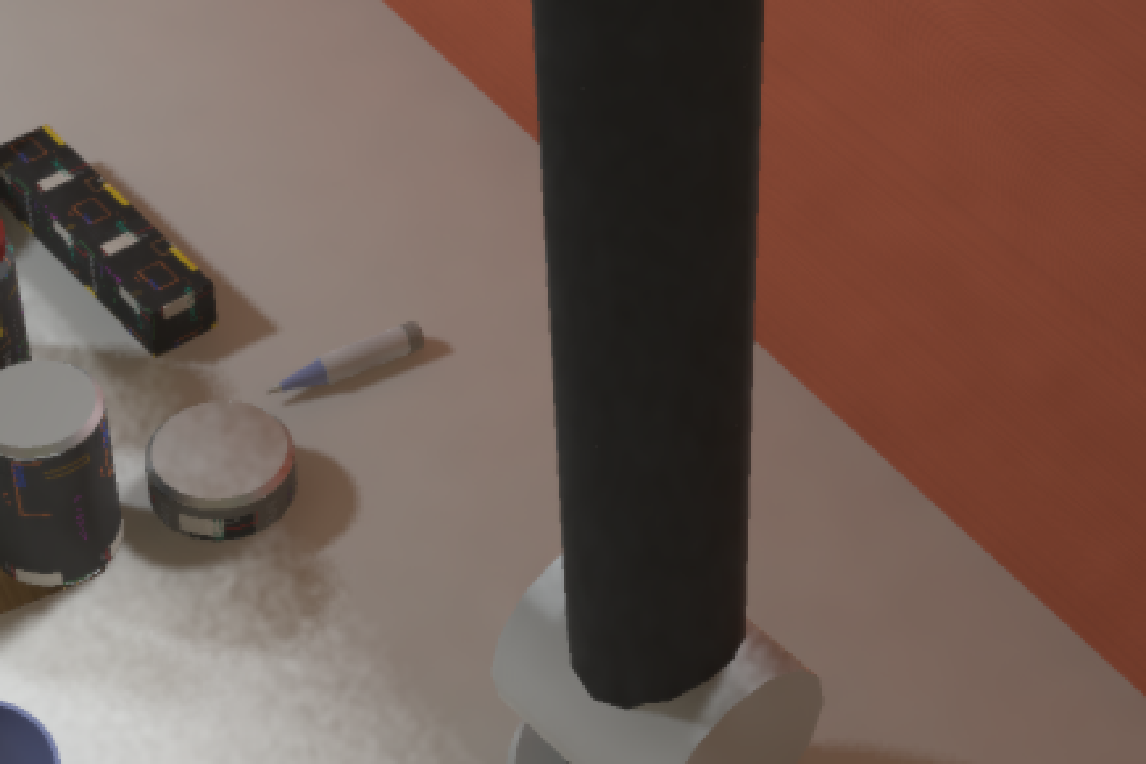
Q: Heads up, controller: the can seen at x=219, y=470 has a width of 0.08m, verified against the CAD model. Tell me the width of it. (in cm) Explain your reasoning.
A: True span ≈ 8.0 cm (from the question)
There's nothing to calculate: the width is 8.0 cm.
